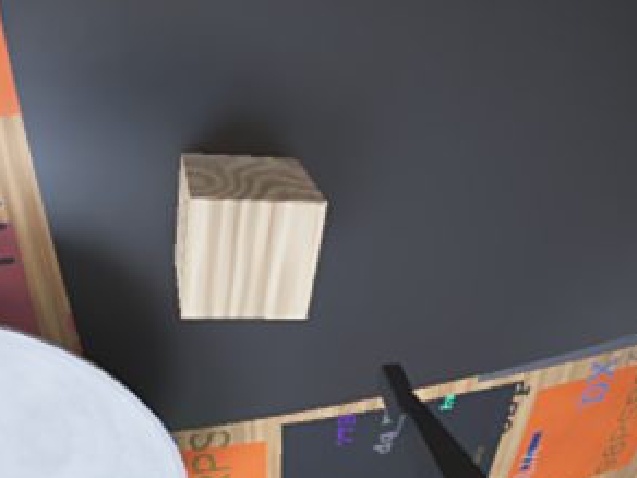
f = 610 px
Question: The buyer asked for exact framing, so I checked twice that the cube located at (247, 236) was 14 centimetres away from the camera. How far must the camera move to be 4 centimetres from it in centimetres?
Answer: 10

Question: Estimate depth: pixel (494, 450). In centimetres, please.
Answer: 26

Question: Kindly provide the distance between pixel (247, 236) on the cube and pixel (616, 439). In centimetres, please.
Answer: 25

